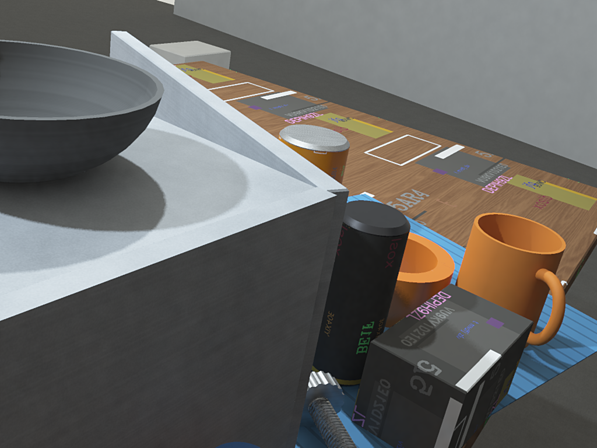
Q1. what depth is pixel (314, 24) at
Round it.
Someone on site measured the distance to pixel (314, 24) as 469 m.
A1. Roughly 469 cm. The 469 m figure must have the wrong number or unit.

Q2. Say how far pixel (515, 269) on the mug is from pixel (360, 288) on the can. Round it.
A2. About 16 cm, straight-line.

